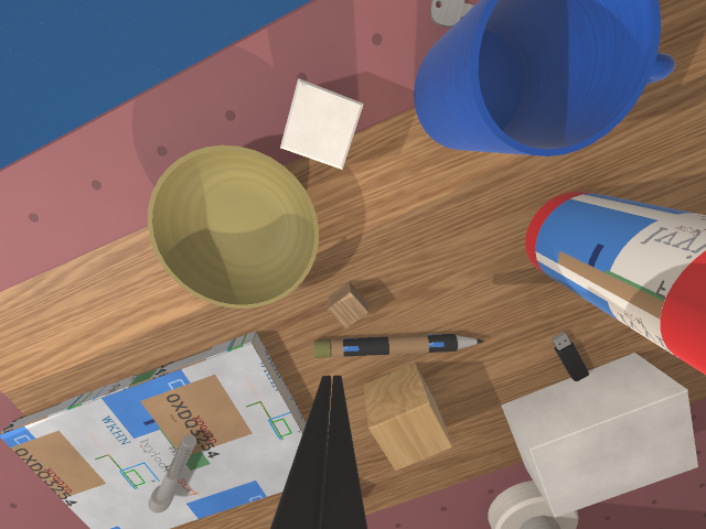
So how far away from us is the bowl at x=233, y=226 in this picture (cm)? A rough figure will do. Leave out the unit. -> 25
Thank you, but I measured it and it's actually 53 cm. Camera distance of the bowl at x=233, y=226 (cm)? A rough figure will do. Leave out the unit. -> 53
